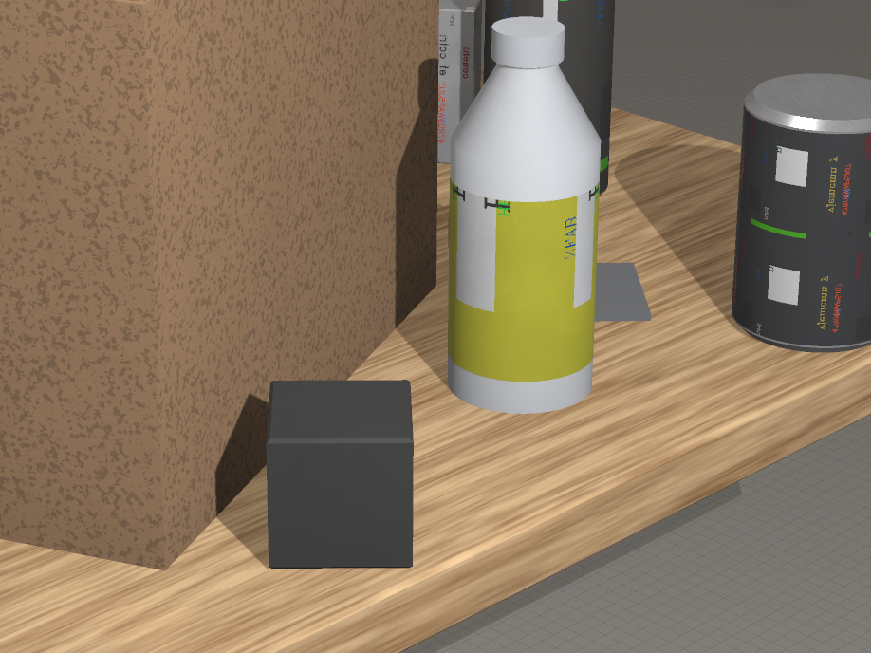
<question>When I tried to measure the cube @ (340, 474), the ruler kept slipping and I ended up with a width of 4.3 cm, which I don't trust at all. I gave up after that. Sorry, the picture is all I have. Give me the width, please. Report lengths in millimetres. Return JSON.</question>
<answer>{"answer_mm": 54}</answer>
